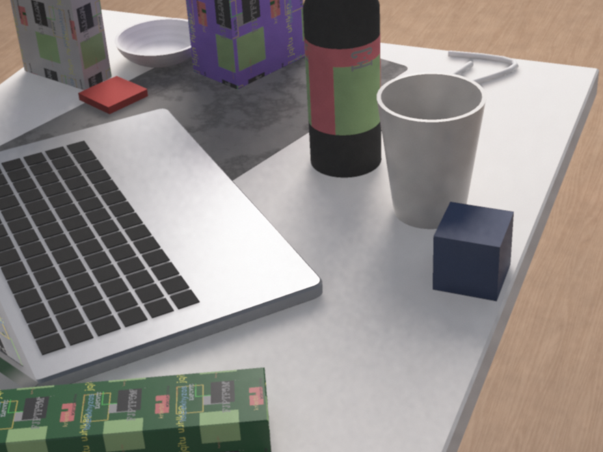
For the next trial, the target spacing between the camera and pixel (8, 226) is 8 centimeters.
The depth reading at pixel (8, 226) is 85 centimeters.
